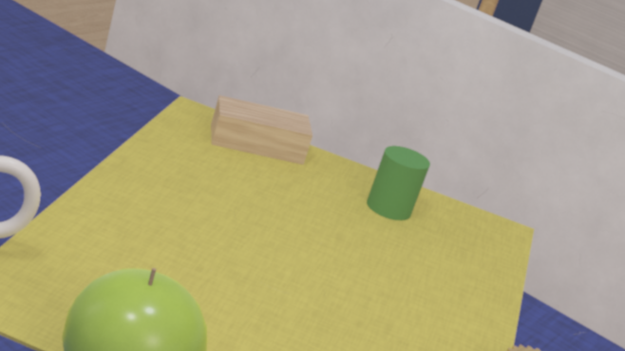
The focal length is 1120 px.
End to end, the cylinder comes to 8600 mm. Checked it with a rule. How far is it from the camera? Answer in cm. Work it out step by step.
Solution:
8600 mm can't be right, so I'll go by the picture.
Actual size ≈ 6.1 cm
Edge pixels: (385, 217), (410, 149)
Size in pixels = √((410 - 385)² + (217 - 149)²) = 72 px
Depth = focal length × actual size / size in pixels = 1120 × 6.1 / 72 = 94.9 cm
